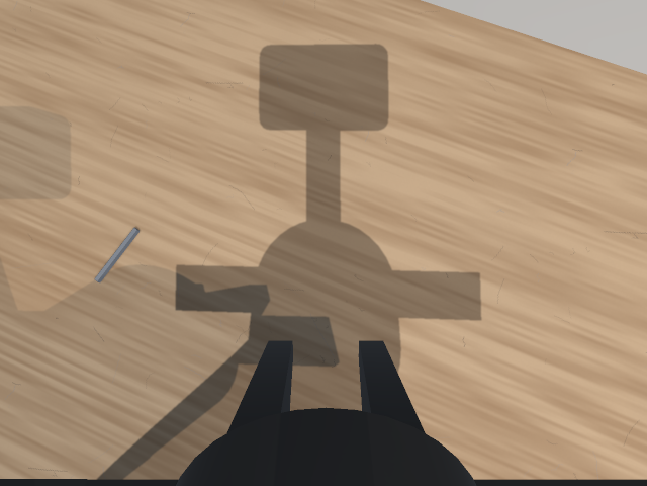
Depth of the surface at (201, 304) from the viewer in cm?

26.4

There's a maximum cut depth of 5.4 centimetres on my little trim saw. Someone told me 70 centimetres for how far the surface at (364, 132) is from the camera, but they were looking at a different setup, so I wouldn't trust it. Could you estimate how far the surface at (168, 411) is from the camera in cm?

25.8

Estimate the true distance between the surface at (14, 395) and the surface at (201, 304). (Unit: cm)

9.7

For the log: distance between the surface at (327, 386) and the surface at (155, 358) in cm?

8

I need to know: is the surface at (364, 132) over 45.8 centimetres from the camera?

nope

